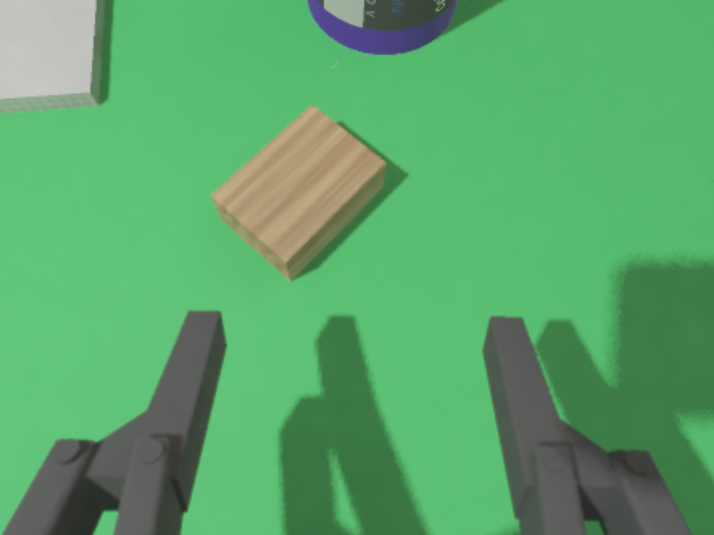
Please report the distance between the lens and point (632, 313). 0.214 m
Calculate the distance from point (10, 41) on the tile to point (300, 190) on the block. 0.138 m
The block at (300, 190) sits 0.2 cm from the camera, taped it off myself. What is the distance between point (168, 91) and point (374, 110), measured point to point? 0.083 m
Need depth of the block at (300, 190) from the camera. About 0.201 m, going by the photo. Is 0.2 cm a typo?
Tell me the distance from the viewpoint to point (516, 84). 0.244 m
